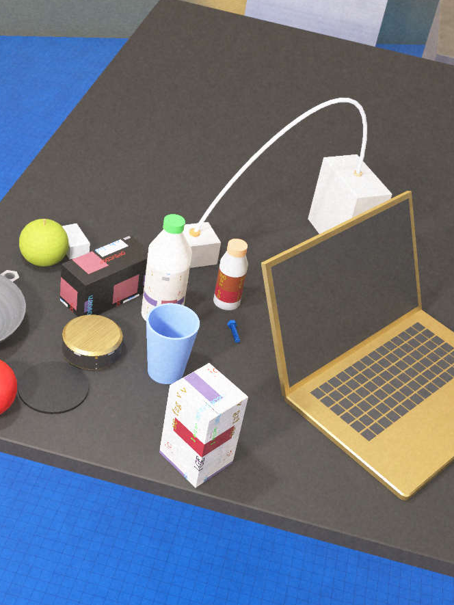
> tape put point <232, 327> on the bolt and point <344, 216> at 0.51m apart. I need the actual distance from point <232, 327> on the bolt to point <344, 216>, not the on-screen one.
0.51m.
